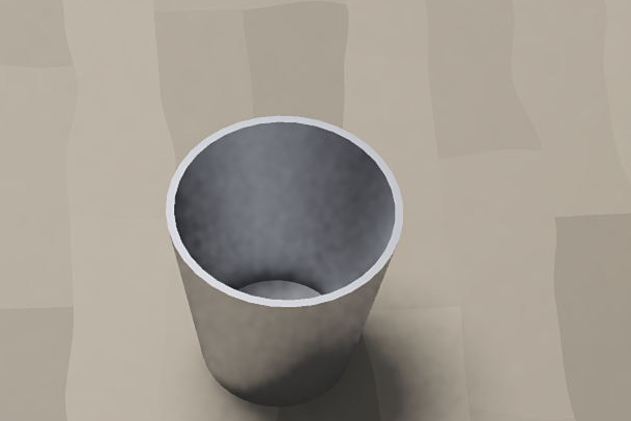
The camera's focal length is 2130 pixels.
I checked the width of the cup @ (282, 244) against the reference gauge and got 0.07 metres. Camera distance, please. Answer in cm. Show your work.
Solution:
Actual size = 7.0 cm (your figure)
Opposite edges: (166, 213), (374, 297)
Size in the image = √((374 − 166)² + (297 − 213)²) = 224 px
Distance = focal length × actual size / size in the image = 2130 × 7.0 / 224 = 66.6 cm
